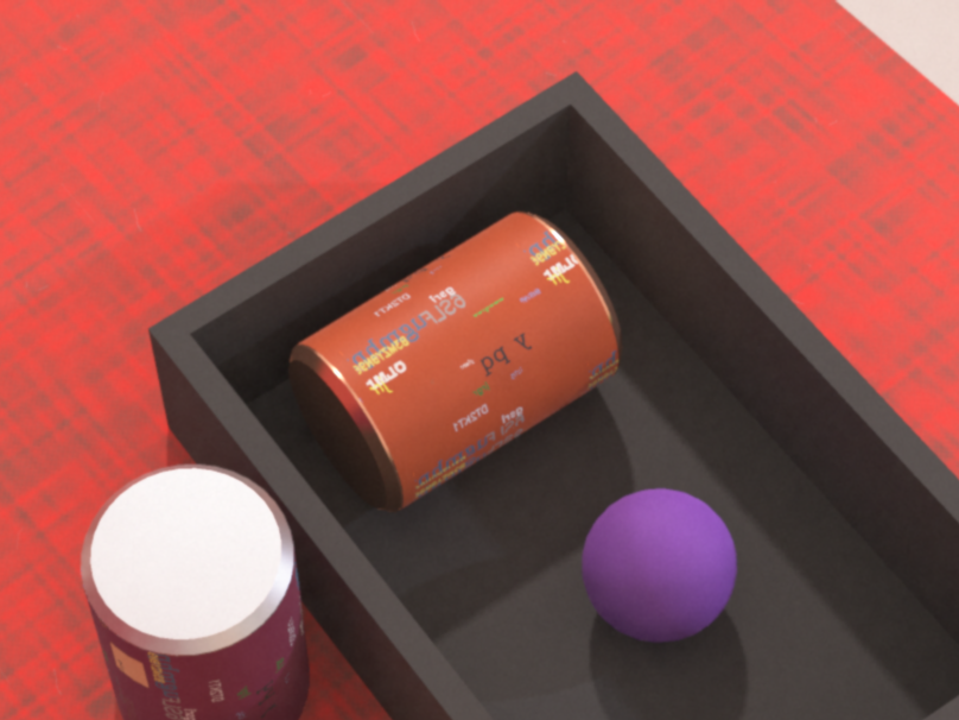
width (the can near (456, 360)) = 7.3 cm.
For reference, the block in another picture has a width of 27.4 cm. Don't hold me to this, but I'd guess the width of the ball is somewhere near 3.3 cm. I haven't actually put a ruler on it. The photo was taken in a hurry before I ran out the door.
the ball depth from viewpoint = 97.1 cm.
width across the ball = 5.5 cm.
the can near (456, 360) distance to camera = 99.9 cm.
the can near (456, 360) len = 12.5 cm.
